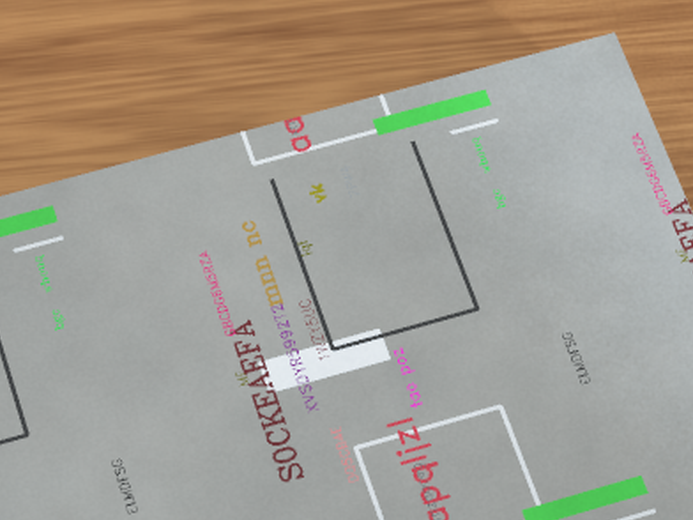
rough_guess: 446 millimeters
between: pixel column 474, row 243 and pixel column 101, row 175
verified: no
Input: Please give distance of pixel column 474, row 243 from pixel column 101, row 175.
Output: About 77 millimeters.
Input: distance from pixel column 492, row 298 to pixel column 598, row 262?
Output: About 23 millimeters.
